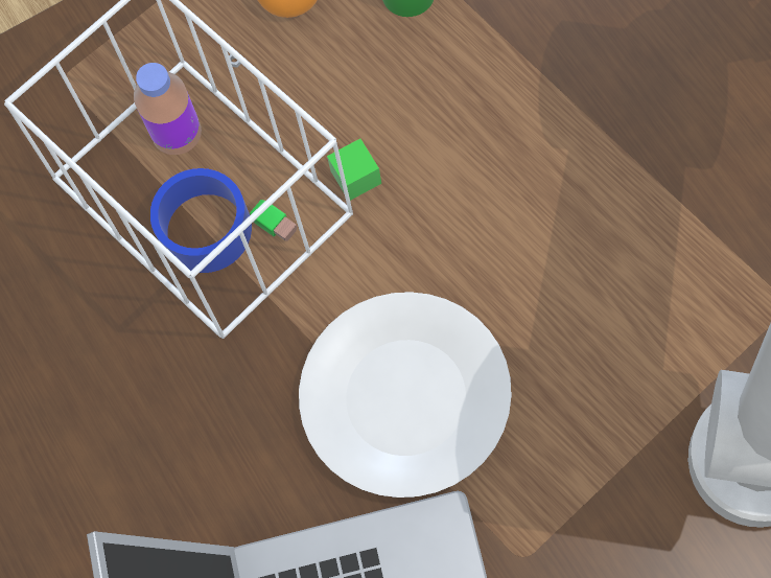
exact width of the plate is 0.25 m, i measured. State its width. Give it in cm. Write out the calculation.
Physical span ≈ 25.0 cm (given)
No estimate is needed, so the answer is 25.0 cm.
